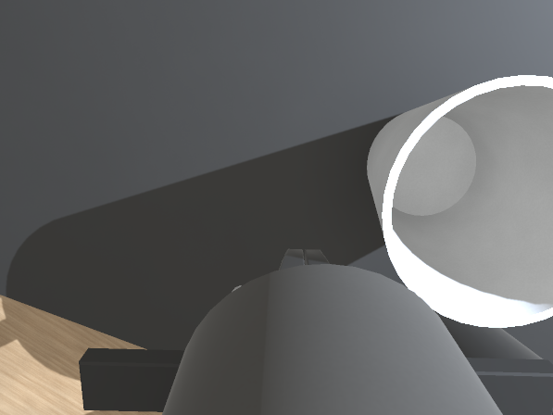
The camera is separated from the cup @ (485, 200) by 22.1 cm.
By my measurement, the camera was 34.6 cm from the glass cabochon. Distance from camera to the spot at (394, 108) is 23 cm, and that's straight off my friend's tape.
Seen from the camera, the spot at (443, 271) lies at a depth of 18.3 cm.
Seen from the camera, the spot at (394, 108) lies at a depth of 23 cm.
